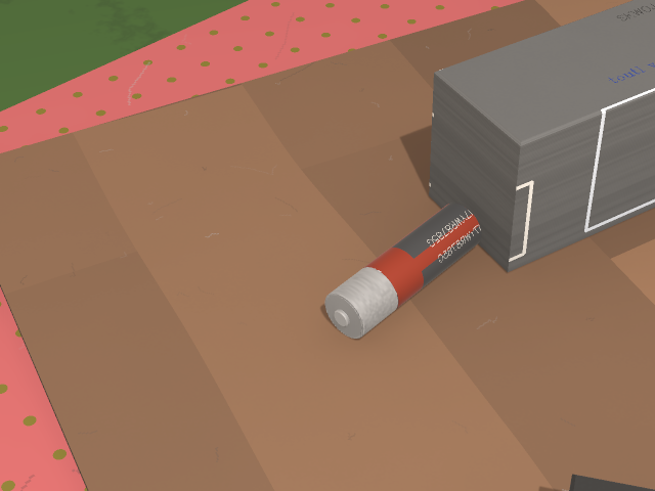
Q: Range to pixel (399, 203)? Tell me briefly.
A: Roughly 37 centimeters.
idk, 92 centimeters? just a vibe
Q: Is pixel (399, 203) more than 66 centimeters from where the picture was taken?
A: no
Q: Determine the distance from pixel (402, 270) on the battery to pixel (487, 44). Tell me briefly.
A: Just about 14 centimeters.
